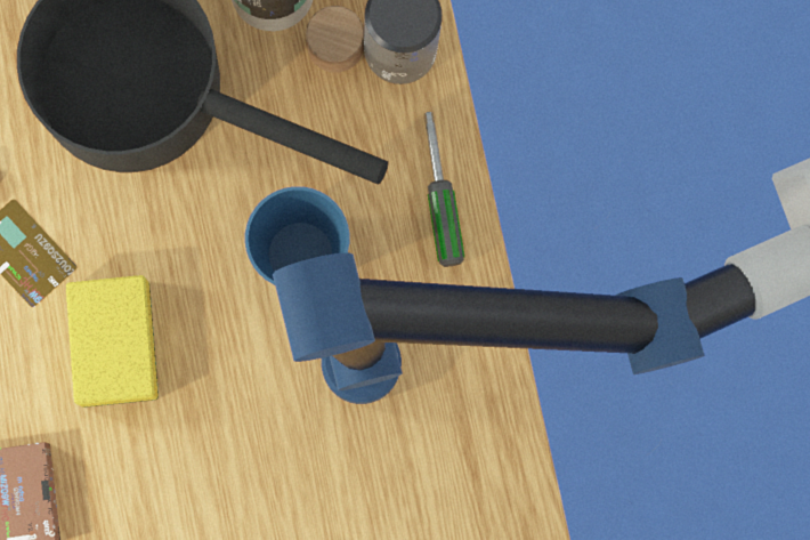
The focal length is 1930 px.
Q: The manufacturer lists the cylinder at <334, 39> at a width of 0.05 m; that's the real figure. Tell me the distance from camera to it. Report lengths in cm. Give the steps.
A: Real size = 5.0 cm (as stated)
Edges: (307, 39), (363, 39)
Size in pixels = 363 - 307 = 56 px
Distance = focal length × real size / size in pixels = 1930 × 5.0 / 56 = 172.3 cm
